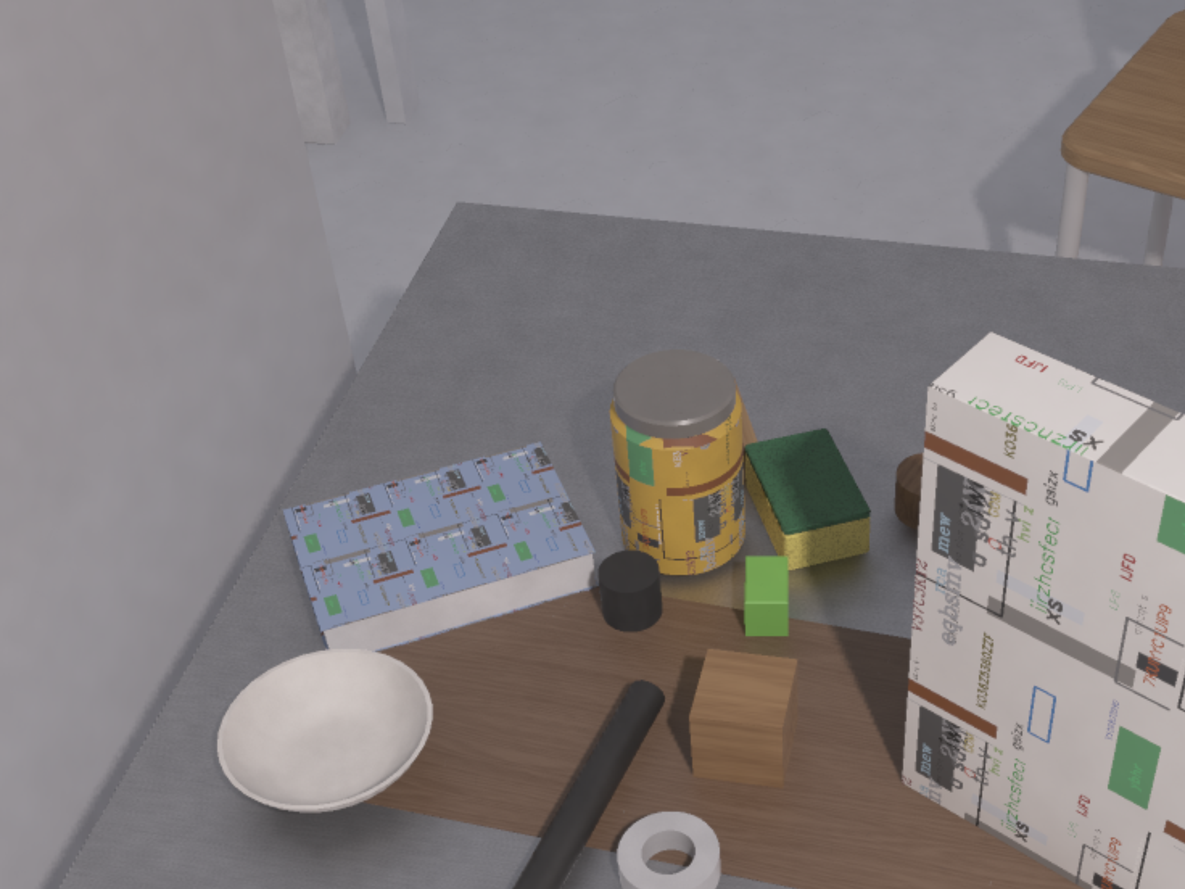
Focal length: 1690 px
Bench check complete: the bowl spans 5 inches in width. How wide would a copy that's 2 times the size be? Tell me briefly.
That would be 10 inches.

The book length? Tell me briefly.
It's 7.3 inches long.

